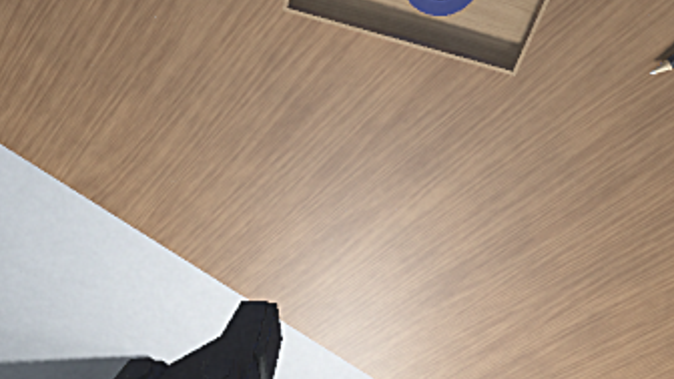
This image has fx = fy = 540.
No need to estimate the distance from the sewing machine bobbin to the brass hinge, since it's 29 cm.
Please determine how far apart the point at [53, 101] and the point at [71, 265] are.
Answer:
~147.2 cm
